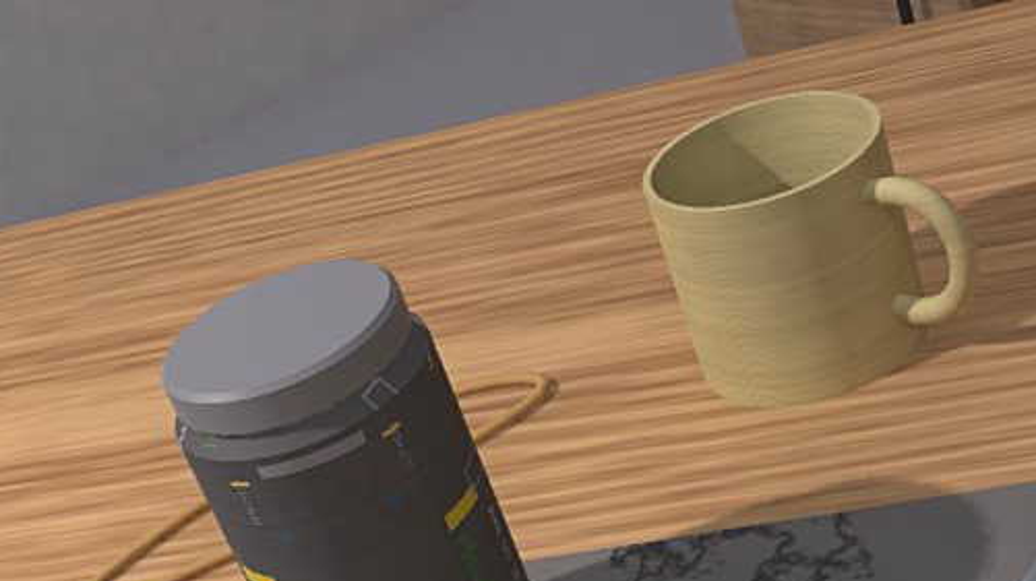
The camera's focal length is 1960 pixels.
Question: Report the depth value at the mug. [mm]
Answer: 687mm

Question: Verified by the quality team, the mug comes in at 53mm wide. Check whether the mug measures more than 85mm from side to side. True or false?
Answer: false

